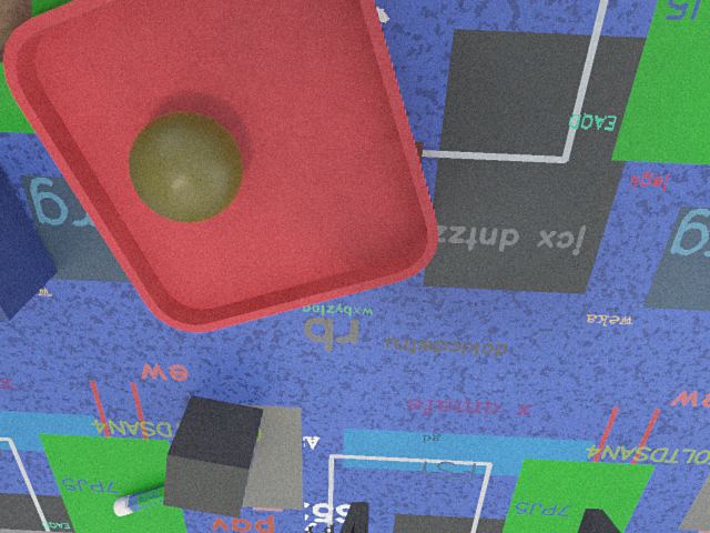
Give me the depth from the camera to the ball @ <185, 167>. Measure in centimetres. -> 17.6 centimeters
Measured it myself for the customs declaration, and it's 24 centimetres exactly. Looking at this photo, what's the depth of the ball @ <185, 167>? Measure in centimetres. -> 24 centimeters
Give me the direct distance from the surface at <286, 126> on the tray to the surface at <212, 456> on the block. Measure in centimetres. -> 21.6 centimeters
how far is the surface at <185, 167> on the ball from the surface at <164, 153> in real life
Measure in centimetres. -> 1.1 centimeters
